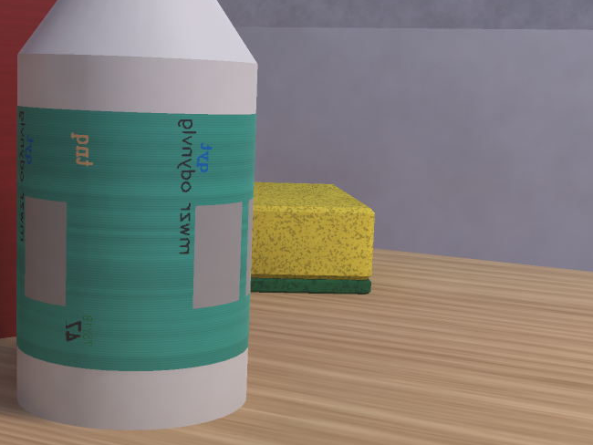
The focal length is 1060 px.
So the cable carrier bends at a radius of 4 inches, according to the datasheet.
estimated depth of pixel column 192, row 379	10 inches
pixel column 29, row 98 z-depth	10 inches
